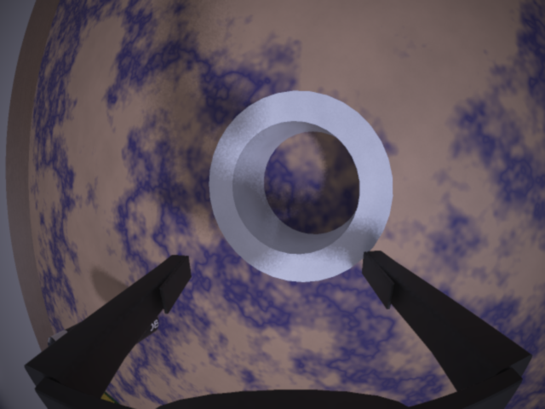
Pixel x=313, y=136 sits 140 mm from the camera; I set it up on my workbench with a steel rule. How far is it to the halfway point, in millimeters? 70 mm.
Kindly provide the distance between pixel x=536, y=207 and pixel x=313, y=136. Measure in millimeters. 138 mm.
